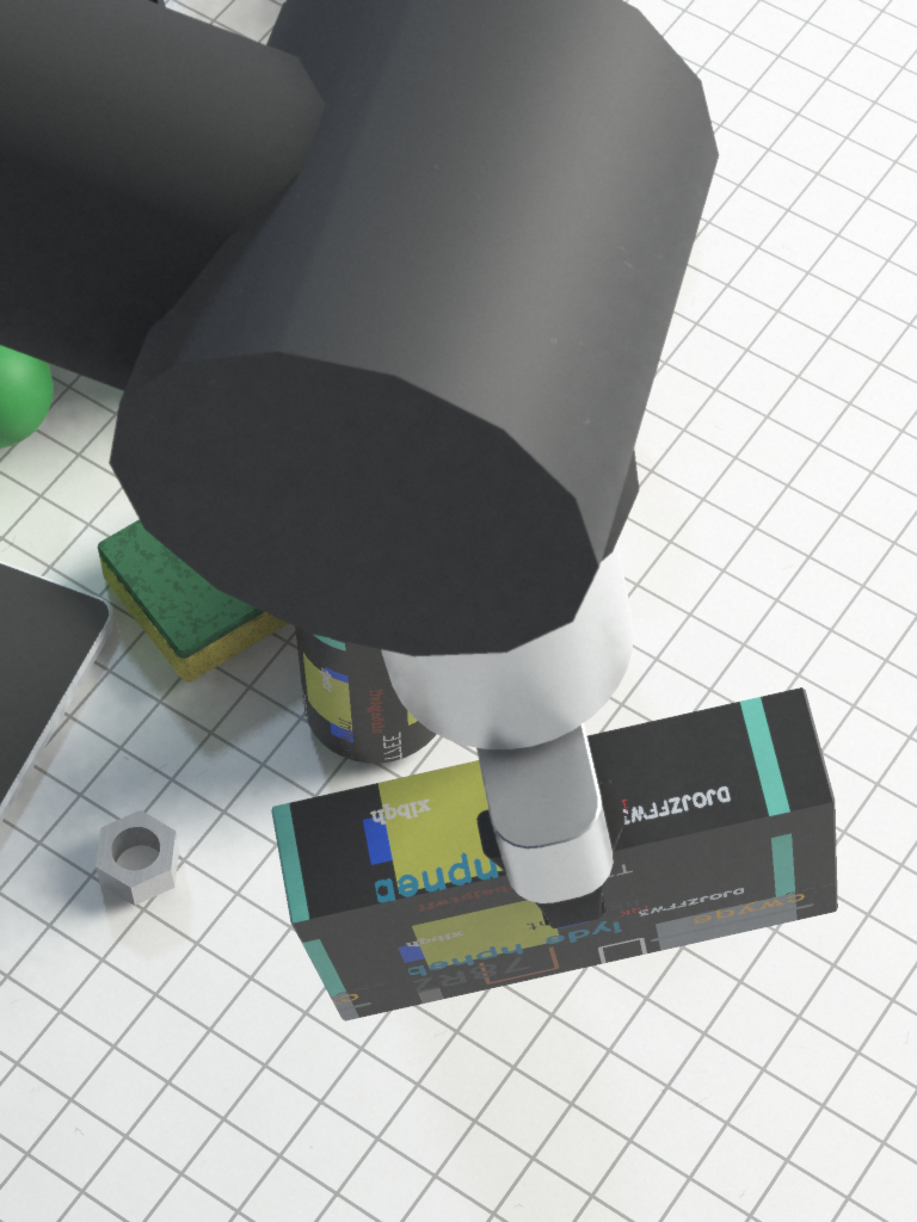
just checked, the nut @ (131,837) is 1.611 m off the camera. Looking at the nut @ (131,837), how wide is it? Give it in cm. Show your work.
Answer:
Distance from the camera = 161.1 cm, as given
Endpoints: (98, 874), (177, 840)
Size in the image = sqrt((177 - 98)^2 + (874 - 840)^2) = 86 px
Focal length: about 2910 px
Actual size = distance from the camera * size in the image / focal length = 161.1 * 86 / 2910 = 4.8 cm
